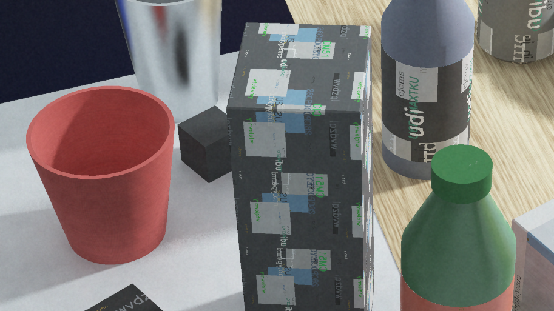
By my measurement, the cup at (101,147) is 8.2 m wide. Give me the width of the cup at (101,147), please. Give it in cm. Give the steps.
8.2 m can't be right, so I'll go by the picture.
Distance from the camera ≈ 91.3 cm
Edge pixels: (50, 199), (173, 145)
Span in the image = sqrt((173 - 50)^2 + (199 - 145)^2) = 134 px
Focal length ≈ 1520 px
Real span = distance from the camera * span in the image / focal length = 91.3 * 134 / 1520 = 8.0 cm
